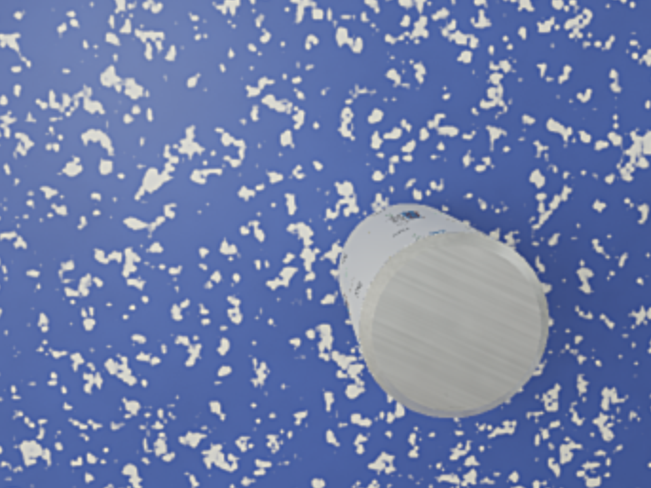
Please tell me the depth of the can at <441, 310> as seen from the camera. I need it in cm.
27.3 centimeters
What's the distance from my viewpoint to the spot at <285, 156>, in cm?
38.5 centimeters
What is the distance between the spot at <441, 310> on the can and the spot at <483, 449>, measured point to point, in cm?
16.4 centimeters
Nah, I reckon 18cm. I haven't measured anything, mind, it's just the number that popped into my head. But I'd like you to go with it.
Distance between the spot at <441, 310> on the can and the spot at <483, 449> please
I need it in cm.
16.4 centimeters
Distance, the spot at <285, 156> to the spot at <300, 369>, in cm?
10.5 centimeters
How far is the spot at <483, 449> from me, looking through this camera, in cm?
40.9 centimeters
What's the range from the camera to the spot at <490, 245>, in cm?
27.2 centimeters
